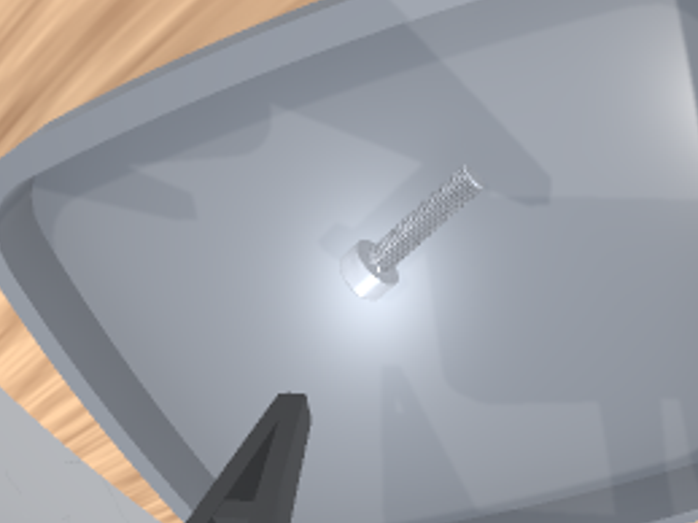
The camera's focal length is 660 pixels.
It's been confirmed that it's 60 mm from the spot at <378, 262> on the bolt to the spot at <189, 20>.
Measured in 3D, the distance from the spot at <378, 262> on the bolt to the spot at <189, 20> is 60 mm.
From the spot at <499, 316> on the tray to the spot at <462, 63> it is 57 mm.
